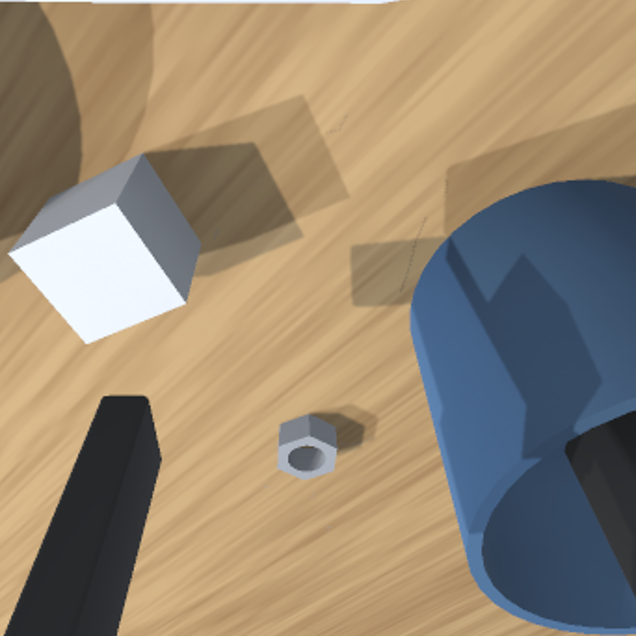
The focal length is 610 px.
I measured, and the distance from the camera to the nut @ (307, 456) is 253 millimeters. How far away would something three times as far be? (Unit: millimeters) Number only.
759
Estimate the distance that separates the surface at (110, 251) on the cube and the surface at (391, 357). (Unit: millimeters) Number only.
112
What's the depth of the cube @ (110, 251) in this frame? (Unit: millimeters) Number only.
159
